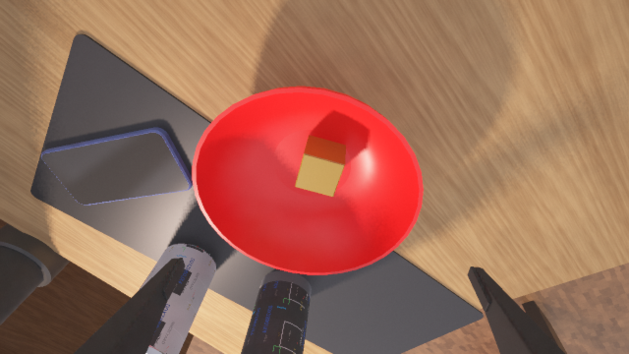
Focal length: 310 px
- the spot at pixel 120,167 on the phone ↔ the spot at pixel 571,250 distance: 18.2 in
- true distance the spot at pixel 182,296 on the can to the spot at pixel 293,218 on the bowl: 5.5 in
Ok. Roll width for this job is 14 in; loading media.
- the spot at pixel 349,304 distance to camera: 15.8 in
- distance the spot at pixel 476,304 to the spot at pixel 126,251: 17.4 in
